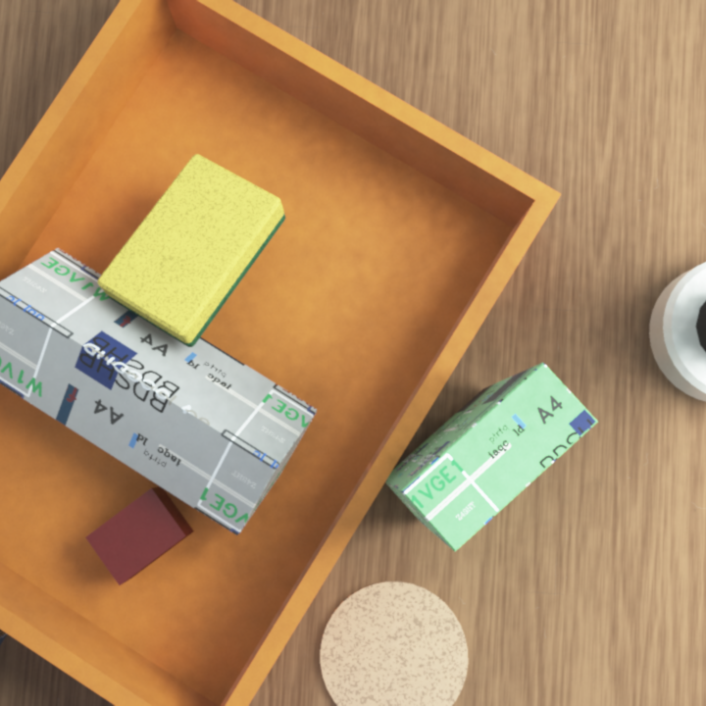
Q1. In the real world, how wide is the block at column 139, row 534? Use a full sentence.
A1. The block at column 139, row 534 has a width of 3.7 cm.

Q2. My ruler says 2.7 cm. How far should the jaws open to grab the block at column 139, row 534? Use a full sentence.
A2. For the block at column 139, row 534, the width is 2.7 cm.

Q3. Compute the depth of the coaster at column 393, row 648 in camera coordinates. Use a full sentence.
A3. The camera sees the coaster at column 393, row 648 at a depth of 44.5 cm.

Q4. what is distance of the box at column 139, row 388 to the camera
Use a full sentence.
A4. The depth at the box at column 139, row 388 is 39.6 cm.

